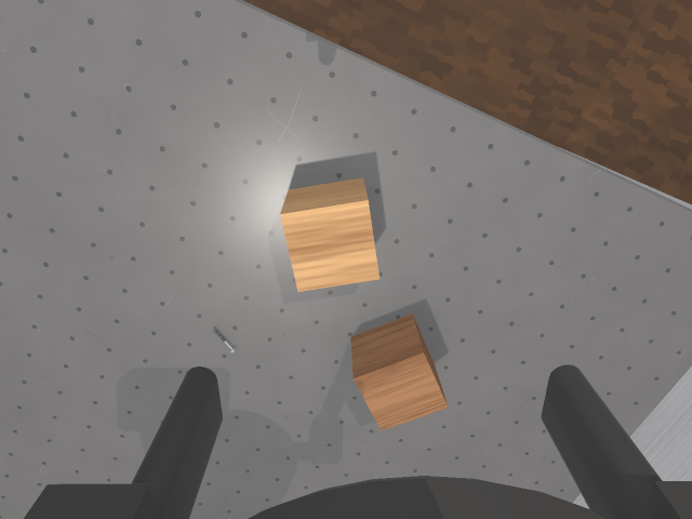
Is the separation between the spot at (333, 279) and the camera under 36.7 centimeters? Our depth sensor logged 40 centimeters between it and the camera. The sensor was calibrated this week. no
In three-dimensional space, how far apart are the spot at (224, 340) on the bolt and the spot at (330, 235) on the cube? approx. 19.7 centimeters
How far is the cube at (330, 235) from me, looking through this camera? approx. 38.3 centimeters
